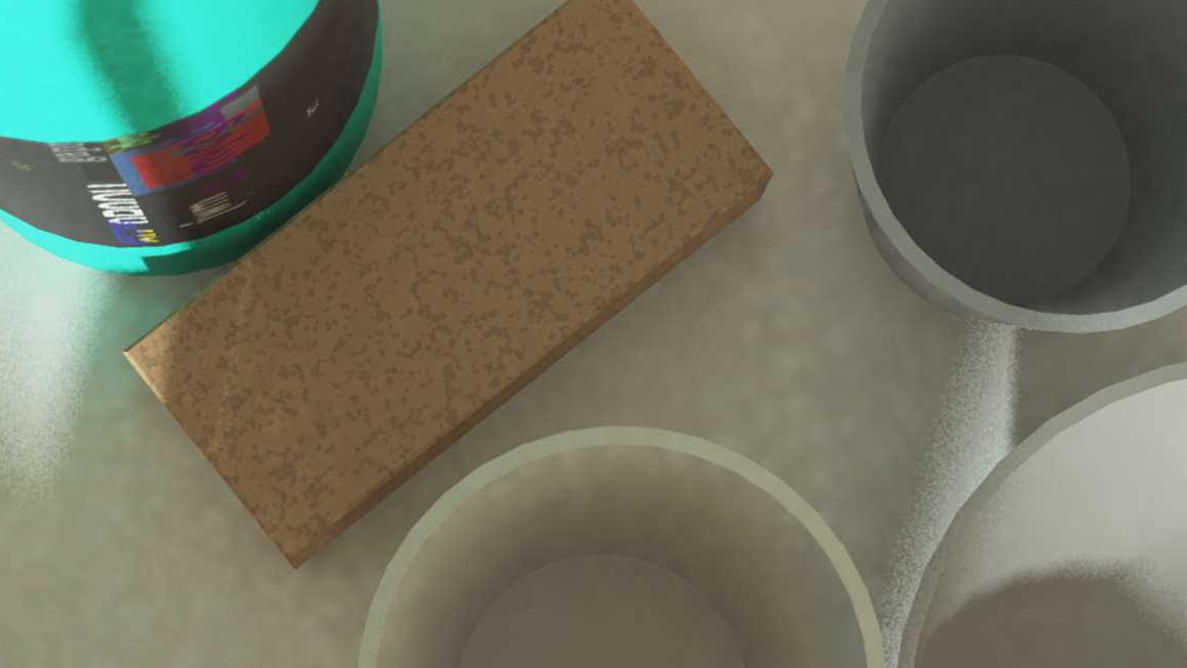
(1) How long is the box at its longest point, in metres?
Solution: 0.113 metres.
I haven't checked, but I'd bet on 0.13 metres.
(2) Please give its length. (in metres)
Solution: 0.113 metres.
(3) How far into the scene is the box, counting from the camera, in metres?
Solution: 0.682 metres.
